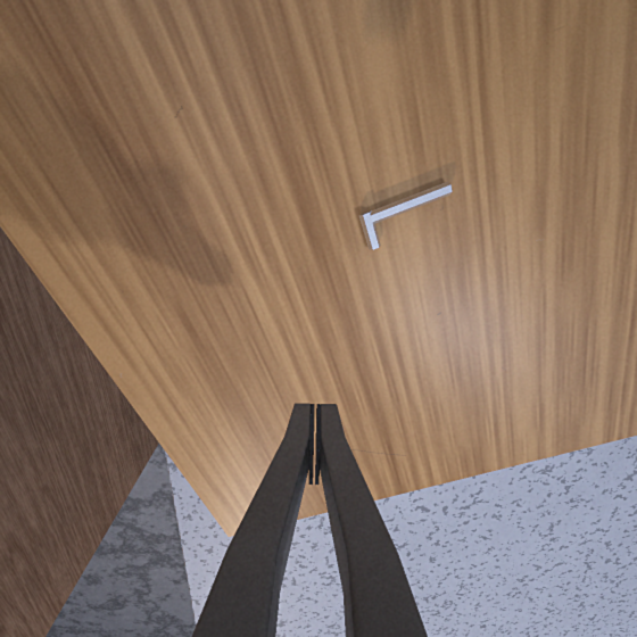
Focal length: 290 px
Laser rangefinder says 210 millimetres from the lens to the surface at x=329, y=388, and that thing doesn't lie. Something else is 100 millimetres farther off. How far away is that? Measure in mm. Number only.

310

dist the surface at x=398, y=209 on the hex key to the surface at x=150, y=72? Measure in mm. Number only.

135

